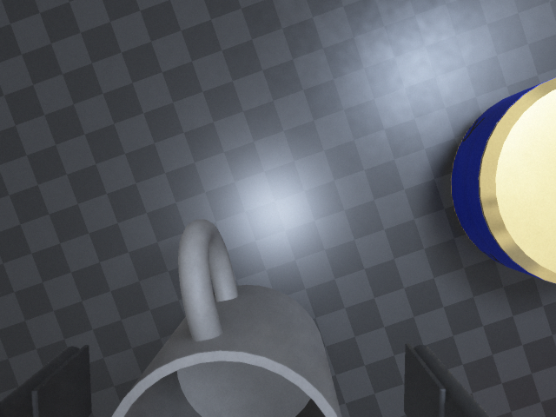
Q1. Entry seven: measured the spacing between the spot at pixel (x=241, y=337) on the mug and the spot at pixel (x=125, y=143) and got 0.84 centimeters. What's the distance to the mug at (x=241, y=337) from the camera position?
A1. 12.3 centimeters

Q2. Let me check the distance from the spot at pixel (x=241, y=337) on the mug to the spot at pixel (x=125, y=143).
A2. That 0.84 centimeters doesn't fit this picture. I'd estimate 11.3 centimeters.

